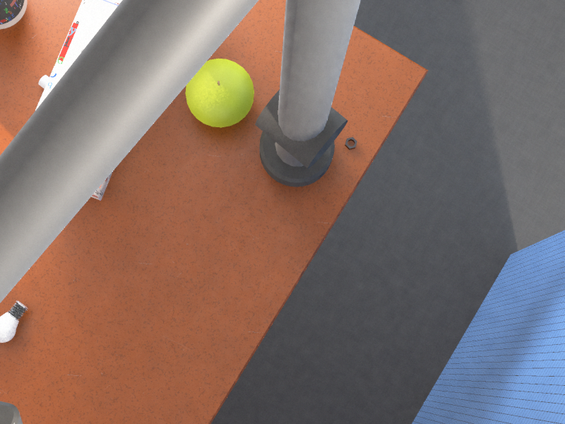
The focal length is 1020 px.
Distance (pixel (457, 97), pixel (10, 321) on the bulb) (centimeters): 104.8
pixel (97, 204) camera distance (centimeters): 119.8
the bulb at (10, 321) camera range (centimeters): 115.1
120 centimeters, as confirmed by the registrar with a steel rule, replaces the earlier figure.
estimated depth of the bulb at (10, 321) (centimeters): 120
